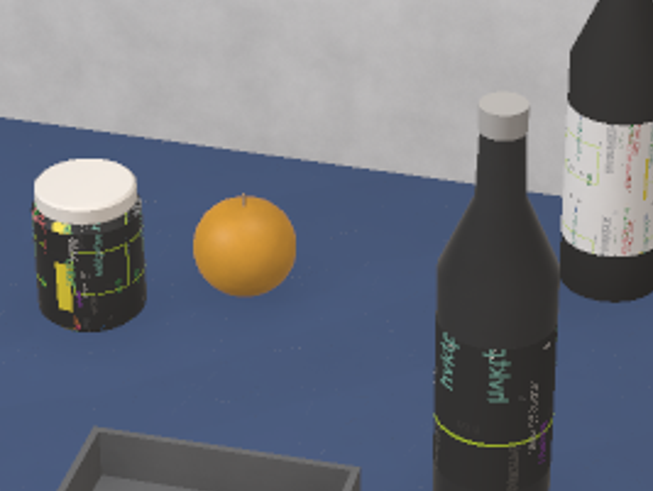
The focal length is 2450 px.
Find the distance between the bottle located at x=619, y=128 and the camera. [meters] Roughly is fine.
roughly 1.7 m
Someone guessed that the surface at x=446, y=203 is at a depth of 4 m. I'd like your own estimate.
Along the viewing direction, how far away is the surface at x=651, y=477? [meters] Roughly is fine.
roughly 1.6 m
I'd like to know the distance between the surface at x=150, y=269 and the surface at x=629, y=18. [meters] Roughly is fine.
roughly 0.4 m
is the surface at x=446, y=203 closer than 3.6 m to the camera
yes
